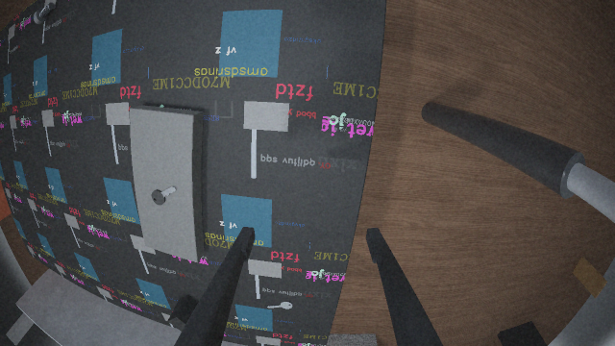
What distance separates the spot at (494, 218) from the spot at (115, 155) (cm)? Around 155.3cm
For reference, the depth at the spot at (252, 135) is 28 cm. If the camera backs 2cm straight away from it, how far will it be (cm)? 30cm
